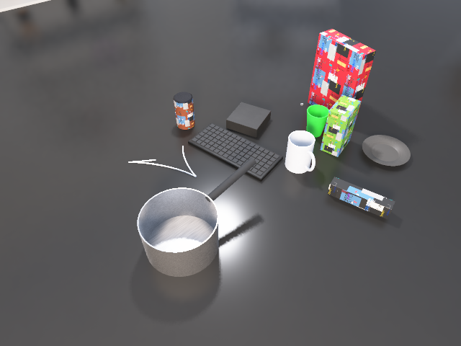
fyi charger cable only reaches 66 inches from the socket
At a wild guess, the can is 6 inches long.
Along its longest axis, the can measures 5 inches.
